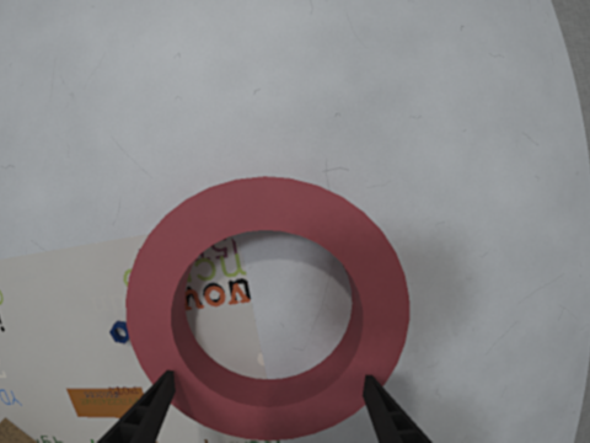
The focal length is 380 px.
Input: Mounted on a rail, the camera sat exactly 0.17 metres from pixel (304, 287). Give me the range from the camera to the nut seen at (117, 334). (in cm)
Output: 16.6 cm from the camera.
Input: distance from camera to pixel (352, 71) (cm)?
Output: The camera is 15.9 cm from pixel (352, 71).
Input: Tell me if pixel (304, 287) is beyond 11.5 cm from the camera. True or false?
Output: True
